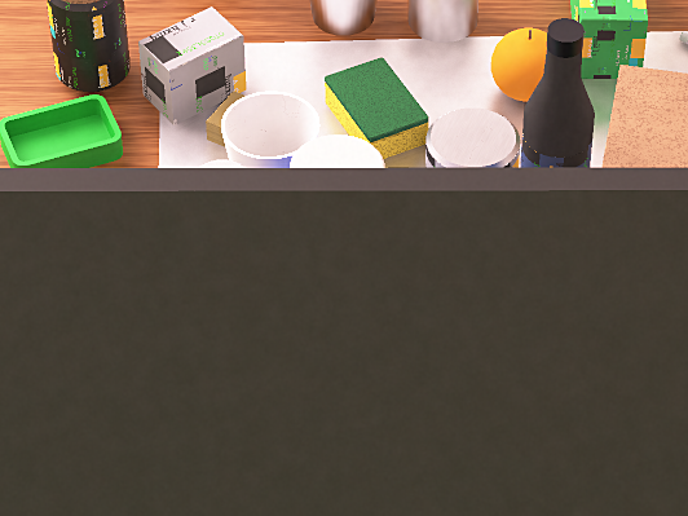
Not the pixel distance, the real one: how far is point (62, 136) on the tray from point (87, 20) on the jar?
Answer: A straight line from point (62, 136) on the tray to point (87, 20) on the jar would be 11 cm long.
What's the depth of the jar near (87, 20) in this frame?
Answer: The distance from the camera to the jar near (87, 20) is 212 cm.
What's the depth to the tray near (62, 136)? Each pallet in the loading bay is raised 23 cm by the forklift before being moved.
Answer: The camera sees the tray near (62, 136) at a depth of 215 cm.
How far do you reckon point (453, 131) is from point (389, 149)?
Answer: Point (453, 131) and point (389, 149) are 6 cm apart.
